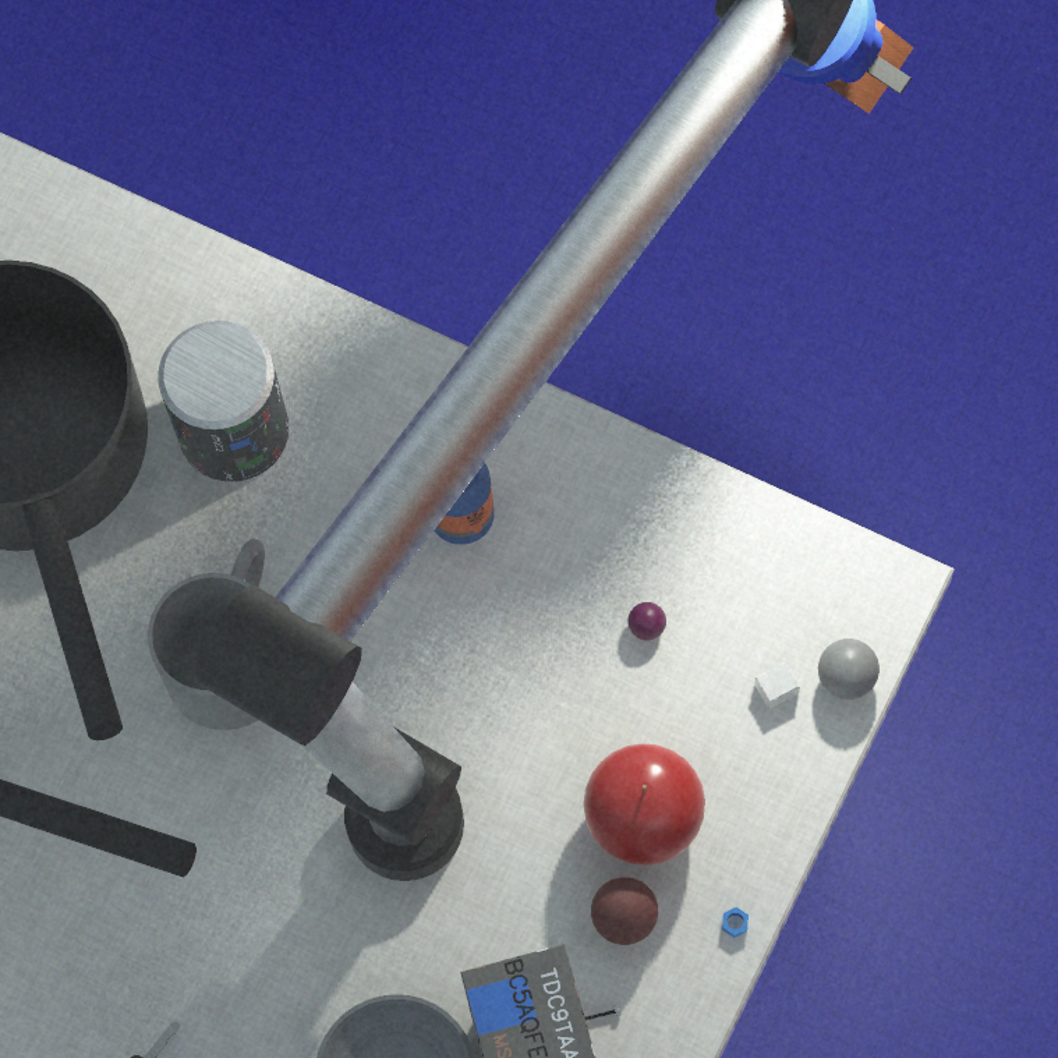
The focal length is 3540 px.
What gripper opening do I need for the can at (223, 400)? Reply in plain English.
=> 0.07 m, roughly.
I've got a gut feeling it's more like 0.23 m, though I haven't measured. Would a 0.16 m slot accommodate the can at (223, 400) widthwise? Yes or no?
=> Yes.
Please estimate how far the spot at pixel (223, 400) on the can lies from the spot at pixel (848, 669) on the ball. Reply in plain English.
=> 0.43 m
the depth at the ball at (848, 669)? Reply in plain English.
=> Somewhere near 2.26 m.
